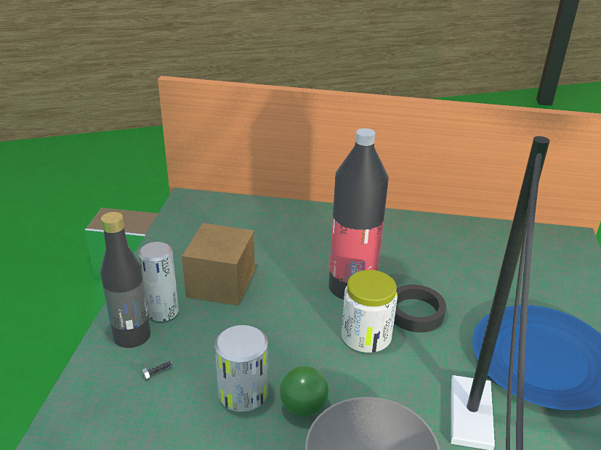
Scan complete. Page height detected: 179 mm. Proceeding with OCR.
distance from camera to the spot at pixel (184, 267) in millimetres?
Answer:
1123
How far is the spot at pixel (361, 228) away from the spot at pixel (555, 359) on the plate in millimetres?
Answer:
383
